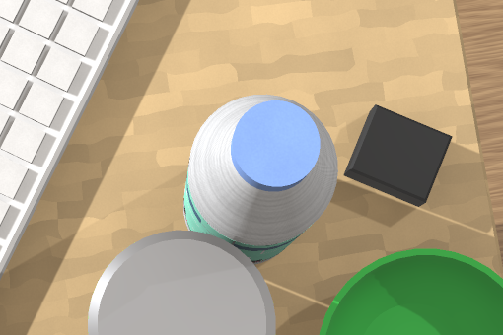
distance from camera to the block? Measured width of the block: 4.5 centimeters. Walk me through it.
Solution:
Actual span = 4.5 cm (as stated)
Edge pixels: (358, 140), (437, 172)
Apparent span = √((437 − 358)² + (172 − 140)²) = 85 px
Focal length ≈ 1280 px
Distance = focal length × actual span / apparent span = 1280 × 4.5 / 85 = 67.8 cm
